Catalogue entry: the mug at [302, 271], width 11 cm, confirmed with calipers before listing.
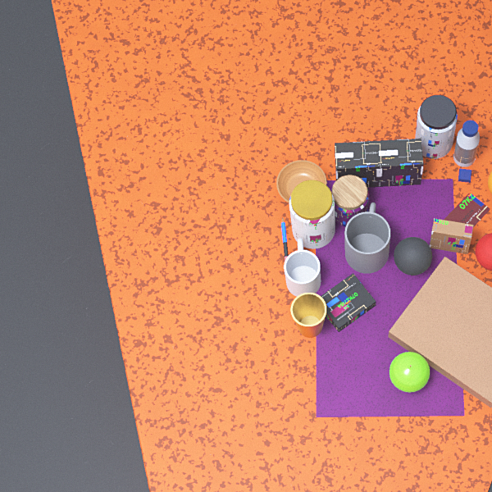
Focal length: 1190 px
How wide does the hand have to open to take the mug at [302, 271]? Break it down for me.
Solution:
True size ≈ 11.0 cm (as stated)
No estimate is needed, so the answer is 11.0 cm.
